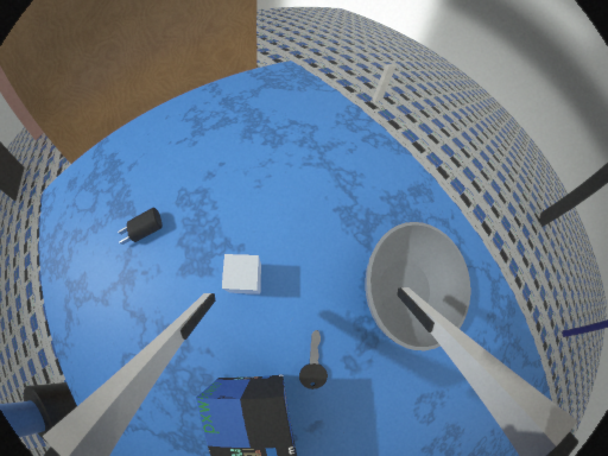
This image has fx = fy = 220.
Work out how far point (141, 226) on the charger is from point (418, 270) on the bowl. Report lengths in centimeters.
28.1 centimetres

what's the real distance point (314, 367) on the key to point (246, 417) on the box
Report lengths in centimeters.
7.7 centimetres

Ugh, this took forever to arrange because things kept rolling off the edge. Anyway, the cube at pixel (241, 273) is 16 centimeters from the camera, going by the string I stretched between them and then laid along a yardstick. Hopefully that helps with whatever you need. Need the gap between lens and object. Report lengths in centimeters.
16 centimetres

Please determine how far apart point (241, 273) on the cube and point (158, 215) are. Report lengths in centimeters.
11.6 centimetres

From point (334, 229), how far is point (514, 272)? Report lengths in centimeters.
161.4 centimetres

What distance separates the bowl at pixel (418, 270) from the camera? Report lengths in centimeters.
20 centimetres

